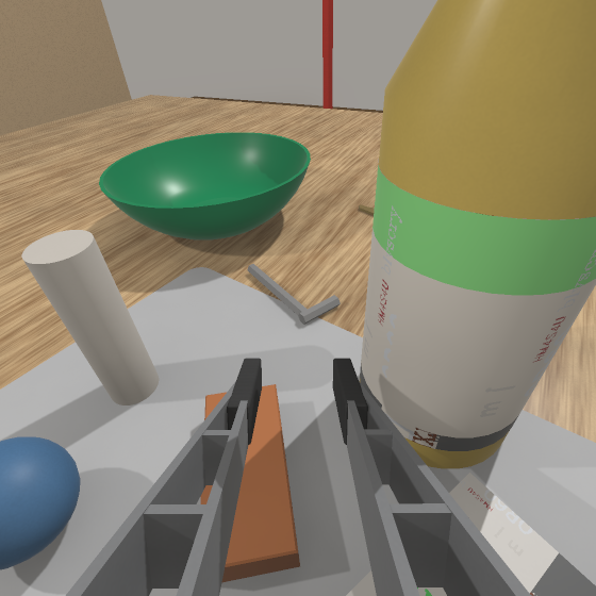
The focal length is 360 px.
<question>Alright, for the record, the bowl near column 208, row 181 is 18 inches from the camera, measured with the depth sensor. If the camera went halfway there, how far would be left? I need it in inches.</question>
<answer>9 inches.</answer>
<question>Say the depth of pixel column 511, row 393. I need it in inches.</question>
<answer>~5.8 inches.</answer>
